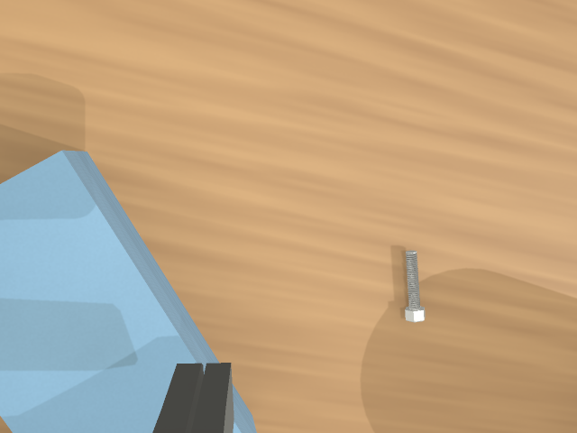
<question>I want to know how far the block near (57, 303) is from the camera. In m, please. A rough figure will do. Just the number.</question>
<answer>0.14</answer>
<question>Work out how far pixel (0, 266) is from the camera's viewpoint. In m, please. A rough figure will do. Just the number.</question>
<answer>0.14</answer>
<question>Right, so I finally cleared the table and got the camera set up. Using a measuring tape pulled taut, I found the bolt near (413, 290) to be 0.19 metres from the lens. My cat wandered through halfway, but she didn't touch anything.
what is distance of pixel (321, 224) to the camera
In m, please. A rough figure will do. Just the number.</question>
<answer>0.19</answer>
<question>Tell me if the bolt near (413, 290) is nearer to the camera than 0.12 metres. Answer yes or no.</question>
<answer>no</answer>
